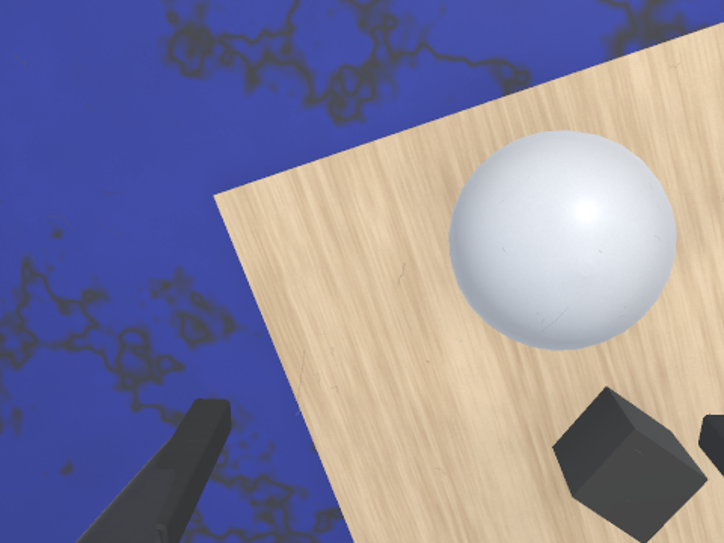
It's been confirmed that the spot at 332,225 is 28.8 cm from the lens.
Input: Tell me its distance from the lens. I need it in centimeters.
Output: 28.8 cm.
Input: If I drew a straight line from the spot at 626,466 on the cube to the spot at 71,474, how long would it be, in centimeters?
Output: 27.4 cm.
